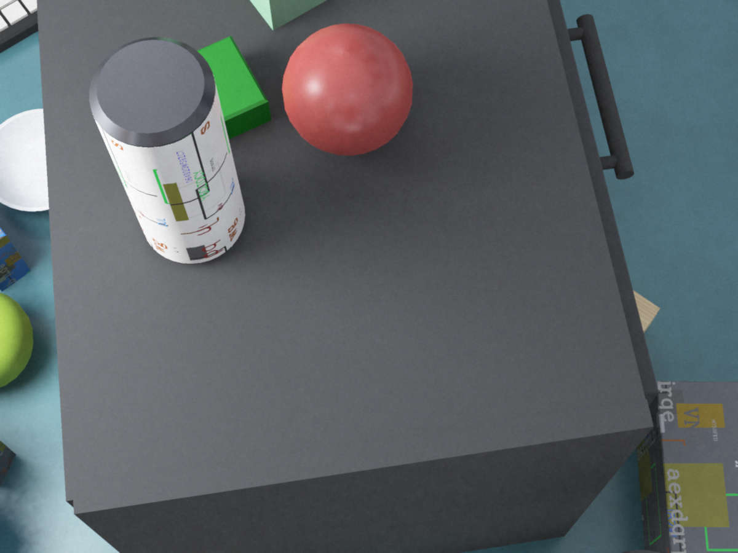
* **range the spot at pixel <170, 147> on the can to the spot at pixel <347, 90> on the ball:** 117 millimeters
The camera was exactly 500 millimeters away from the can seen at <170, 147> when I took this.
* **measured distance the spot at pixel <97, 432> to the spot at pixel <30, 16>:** 537 millimeters
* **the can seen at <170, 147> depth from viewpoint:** 500 millimeters
